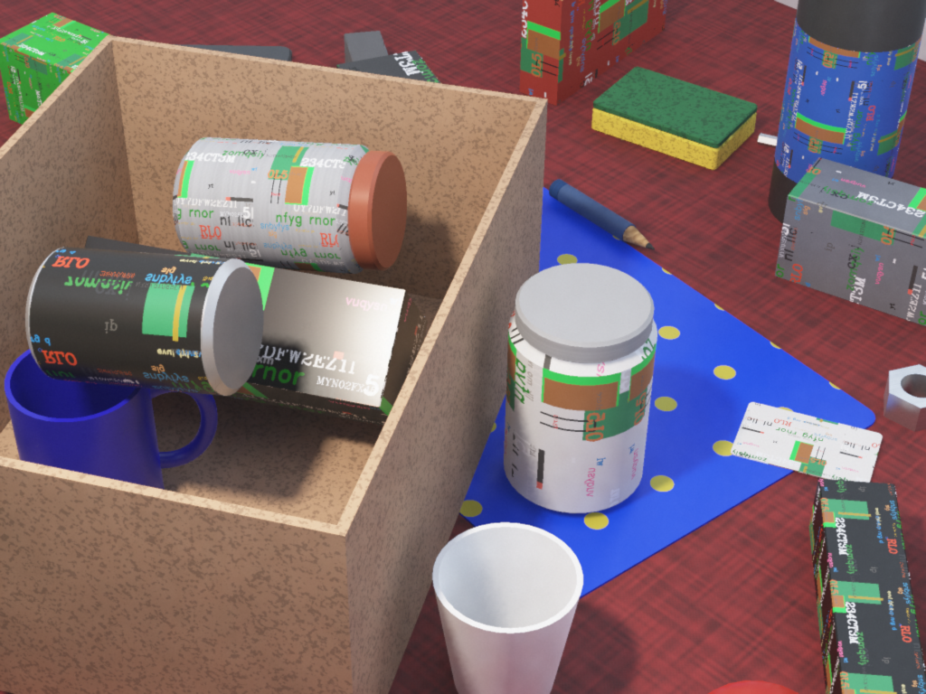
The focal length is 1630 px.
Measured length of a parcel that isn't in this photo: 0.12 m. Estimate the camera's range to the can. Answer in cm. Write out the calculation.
Actual span ≈ 12.7 cm
Opposite edges: (25, 312), (262, 329)
Span in the image = √((262 - 25)² + (329 - 312)²) = 238 px
Distance from the camera = focal length × actual span / span in the image = 1630 × 12.7 / 238 = 87.0 cm
